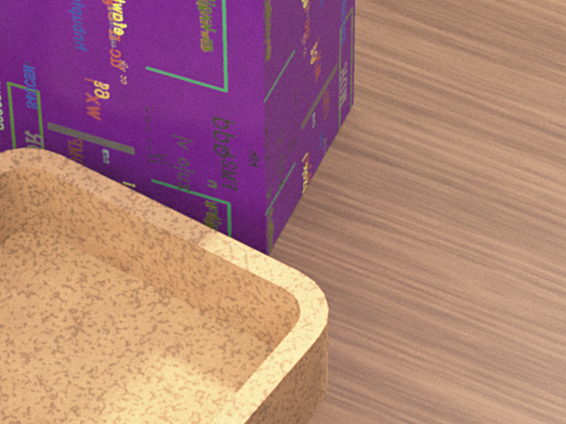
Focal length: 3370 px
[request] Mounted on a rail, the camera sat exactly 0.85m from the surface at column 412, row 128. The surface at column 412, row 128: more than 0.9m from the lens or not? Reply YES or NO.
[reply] NO.
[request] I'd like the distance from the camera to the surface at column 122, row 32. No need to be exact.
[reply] 0.78m.
